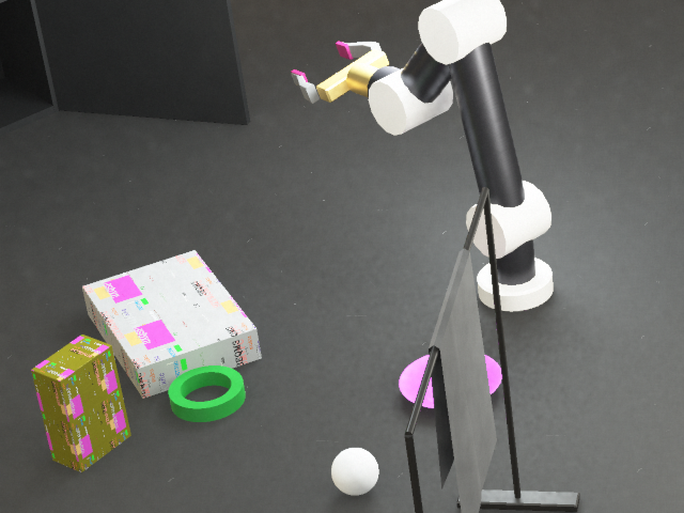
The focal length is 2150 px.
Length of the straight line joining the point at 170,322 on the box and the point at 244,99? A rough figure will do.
around 0.7 metres
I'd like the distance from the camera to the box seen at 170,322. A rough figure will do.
around 3.3 metres
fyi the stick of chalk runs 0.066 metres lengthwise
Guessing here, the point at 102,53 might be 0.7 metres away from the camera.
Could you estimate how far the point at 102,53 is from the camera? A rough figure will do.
around 3.9 metres
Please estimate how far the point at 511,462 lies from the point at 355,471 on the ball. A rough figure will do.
around 0.2 metres
